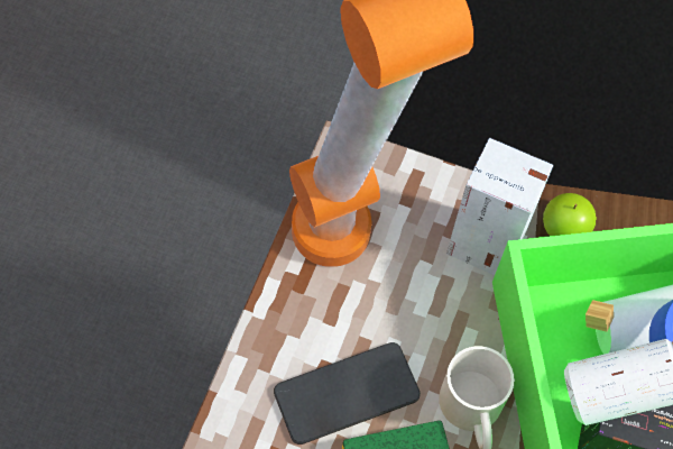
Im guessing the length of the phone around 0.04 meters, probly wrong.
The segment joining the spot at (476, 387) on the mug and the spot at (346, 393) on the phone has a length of 0.15 meters.
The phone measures 0.08 meters across.
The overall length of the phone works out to 0.16 meters.
